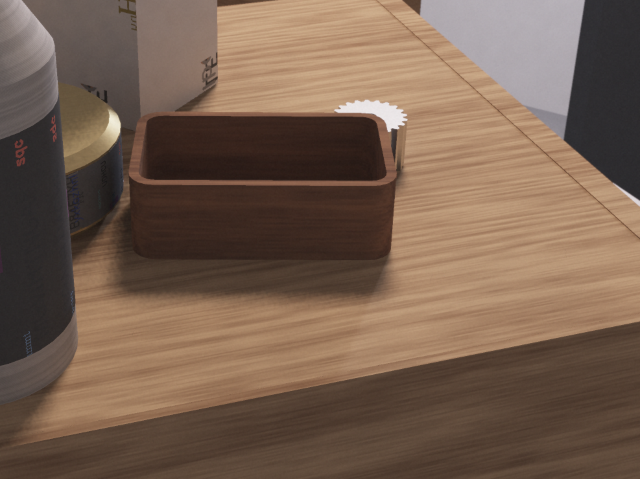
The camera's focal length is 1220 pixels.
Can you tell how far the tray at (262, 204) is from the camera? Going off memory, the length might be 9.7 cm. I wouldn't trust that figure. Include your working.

True size ≈ 9.6 cm
Edge pixels: (129, 185), (395, 186)
Size in pixels = √((395 - 129)² + (186 - 185)²) = 266 px
Distance = focal length × true size / size in pixels = 1220 × 9.6 / 266 = 44.0 cm
